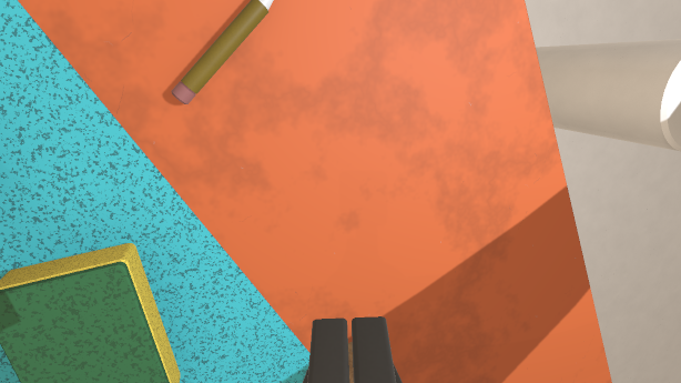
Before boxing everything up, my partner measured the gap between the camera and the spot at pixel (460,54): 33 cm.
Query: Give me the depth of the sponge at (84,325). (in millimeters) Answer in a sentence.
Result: The depth is 270 millimeters.
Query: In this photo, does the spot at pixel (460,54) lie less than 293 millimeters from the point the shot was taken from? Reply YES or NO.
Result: NO
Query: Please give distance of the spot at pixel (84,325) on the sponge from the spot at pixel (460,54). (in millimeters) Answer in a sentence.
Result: It comes to 342 millimeters.
